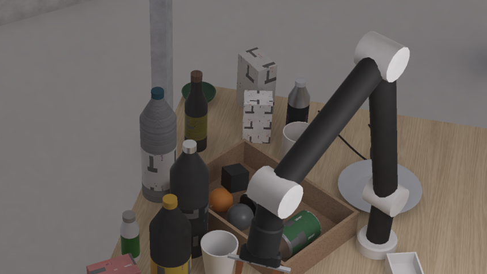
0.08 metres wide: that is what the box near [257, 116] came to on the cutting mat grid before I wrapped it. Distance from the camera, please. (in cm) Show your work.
Real size ≈ 8.0 cm, as given
Edges: (242, 115), (272, 117)
Apparent size = √((272 − 242)² + (117 − 115)²) = 30 px
Focal length ≈ 970 px
Depth = focal length × real size ÷ apparent size = 970 × 8.0 ÷ 30 = 258.7 cm
